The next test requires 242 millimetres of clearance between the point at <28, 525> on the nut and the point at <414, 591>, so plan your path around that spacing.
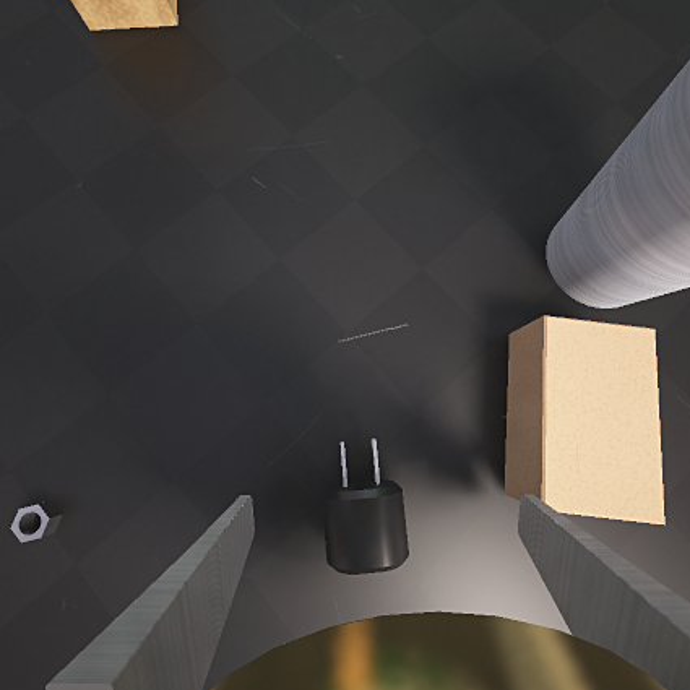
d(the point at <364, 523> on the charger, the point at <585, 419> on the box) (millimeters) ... 89
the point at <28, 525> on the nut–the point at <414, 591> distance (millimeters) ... 159
